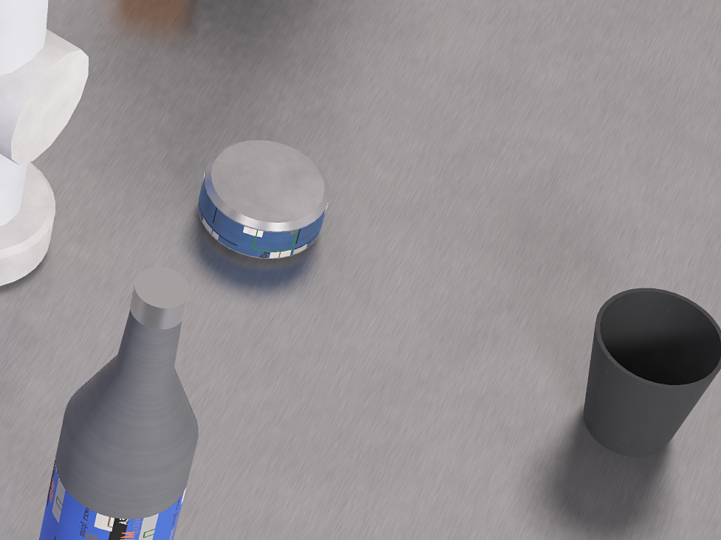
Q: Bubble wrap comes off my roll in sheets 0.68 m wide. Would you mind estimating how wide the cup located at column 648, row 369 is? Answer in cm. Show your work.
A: Distance ≈ 210.8 cm
Opposite edges: (593, 335), (694, 406)
Size in the image = √((694 − 593)² + (406 − 335)²) = 123 px
Focal length ≈ 3320 px
Real size = distance × size in the image / focal length = 210.8 × 123 / 3320 = 7.8 cm
